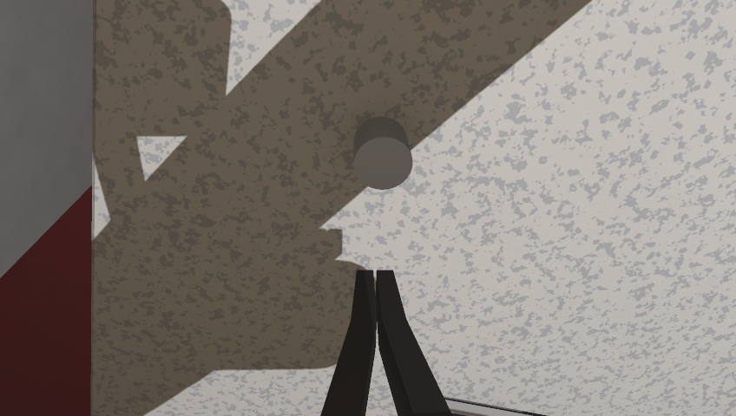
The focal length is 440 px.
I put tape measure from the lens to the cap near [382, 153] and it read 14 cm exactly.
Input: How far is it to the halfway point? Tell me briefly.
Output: That comes to 7 cm.
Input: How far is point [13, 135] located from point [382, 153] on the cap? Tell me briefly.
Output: Straight line: 49.1 cm.
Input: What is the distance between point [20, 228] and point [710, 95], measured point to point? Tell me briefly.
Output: I get 64 cm.
